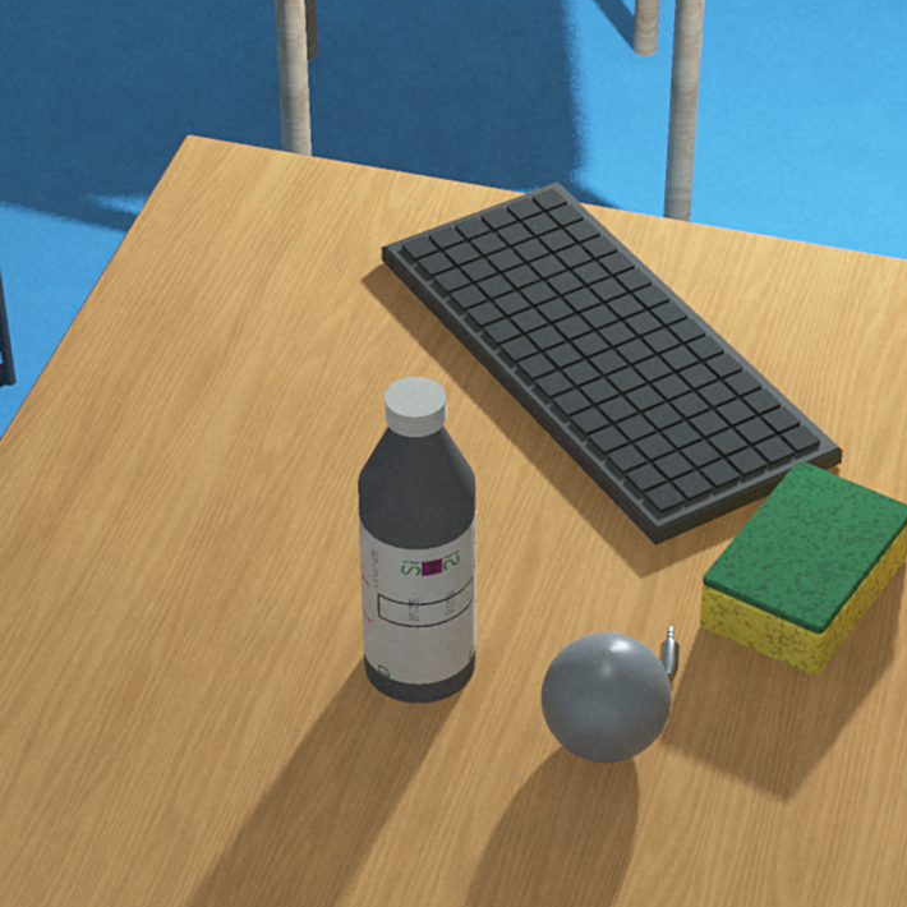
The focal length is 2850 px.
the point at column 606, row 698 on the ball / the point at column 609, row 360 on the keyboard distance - 0.31m
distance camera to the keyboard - 1.68m
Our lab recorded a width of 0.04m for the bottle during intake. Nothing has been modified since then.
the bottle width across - 0.04m
